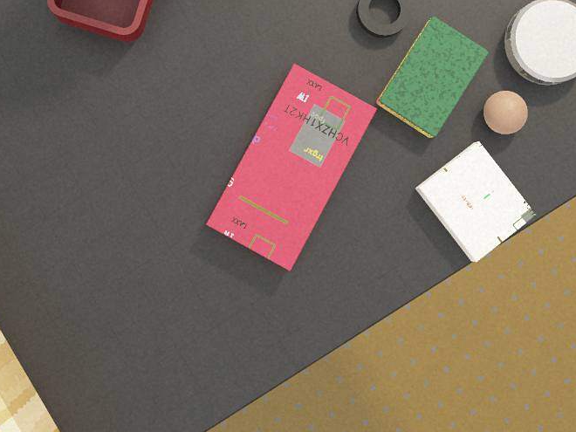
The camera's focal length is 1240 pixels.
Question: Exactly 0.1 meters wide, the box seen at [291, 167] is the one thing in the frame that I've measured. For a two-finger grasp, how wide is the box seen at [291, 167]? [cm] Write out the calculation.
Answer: True size = 10.0 cm (given)
So the width is 10.0 cm.
